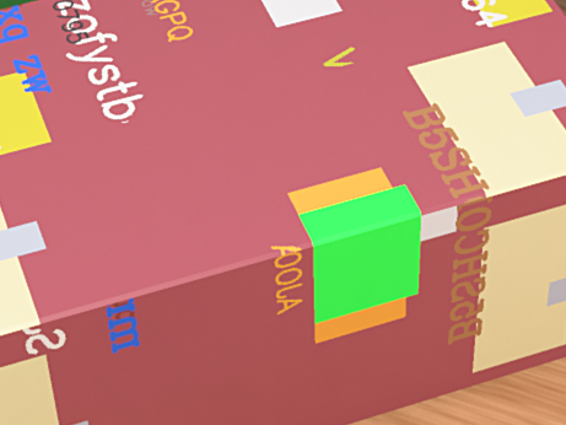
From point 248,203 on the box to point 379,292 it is 35 mm.
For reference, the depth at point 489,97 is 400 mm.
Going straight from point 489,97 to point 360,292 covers 54 mm.
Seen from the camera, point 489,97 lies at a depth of 400 mm.
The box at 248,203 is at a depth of 379 mm.
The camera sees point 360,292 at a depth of 387 mm.
